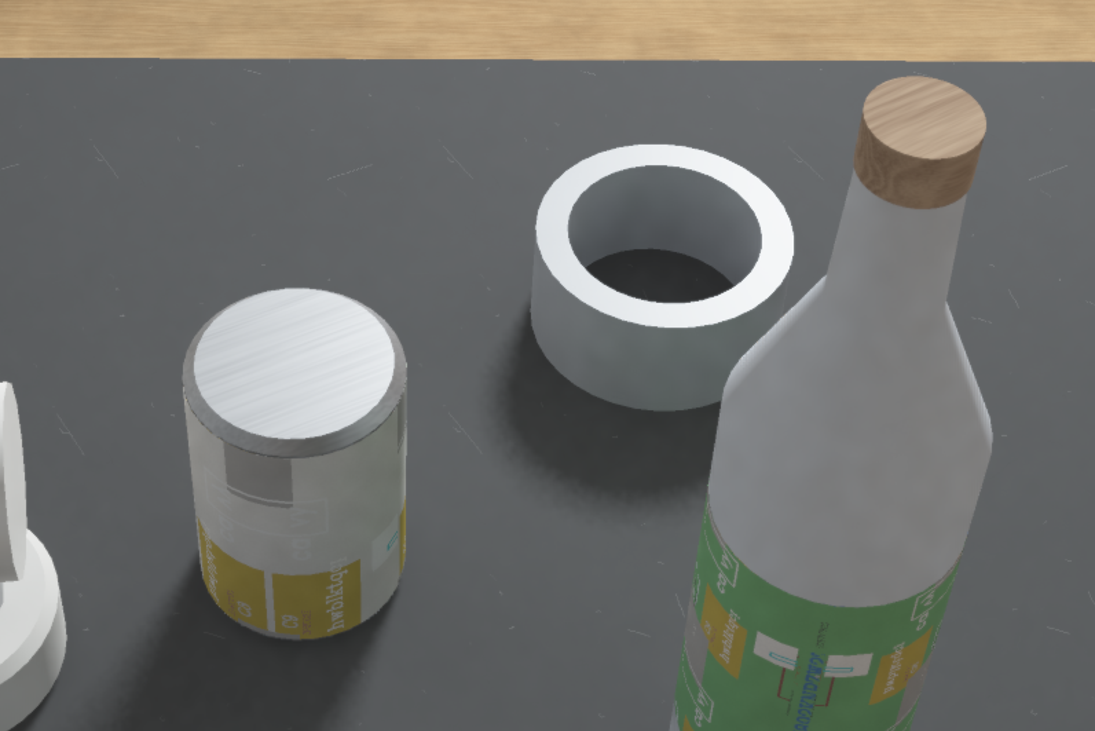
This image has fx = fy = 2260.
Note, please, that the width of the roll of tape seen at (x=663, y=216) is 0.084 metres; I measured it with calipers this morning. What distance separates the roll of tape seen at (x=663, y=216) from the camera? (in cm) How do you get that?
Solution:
Actual span = 8.4 cm, as given
Edge pixels: (534, 263), (786, 291)
Span in pixels = sqrt((786 - 534)^2 + (291 - 263)^2) = 254 px
Distance from the camera = focal length * actual span / span in pixels = 2260 * 8.4 / 254 = 74.7 cm
